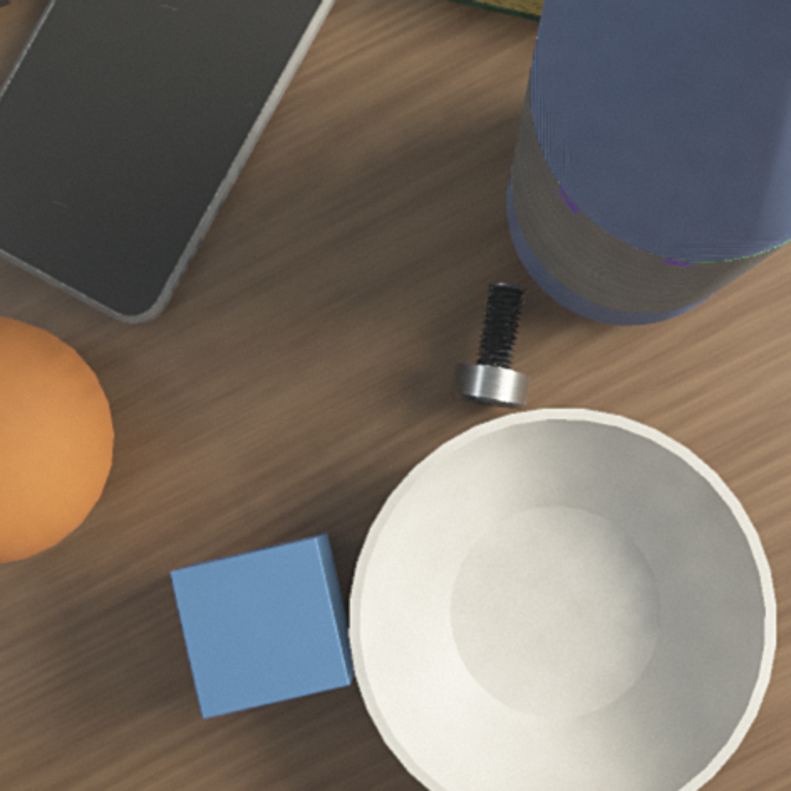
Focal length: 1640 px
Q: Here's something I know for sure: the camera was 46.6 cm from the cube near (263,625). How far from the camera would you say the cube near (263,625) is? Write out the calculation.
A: Distance from the camera = 46.6 cm (your figure)
So the depth is 46.6 cm.
